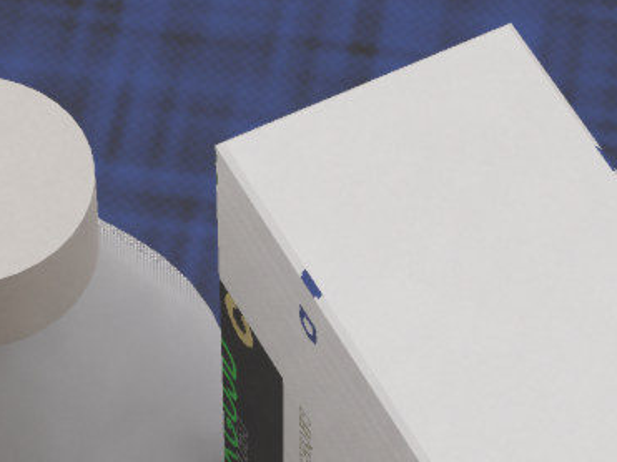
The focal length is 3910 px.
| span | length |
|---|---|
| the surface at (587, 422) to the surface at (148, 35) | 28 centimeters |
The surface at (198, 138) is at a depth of 69 centimeters.
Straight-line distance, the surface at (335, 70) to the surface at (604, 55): 5 centimeters.
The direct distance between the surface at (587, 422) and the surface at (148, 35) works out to 28 centimeters.
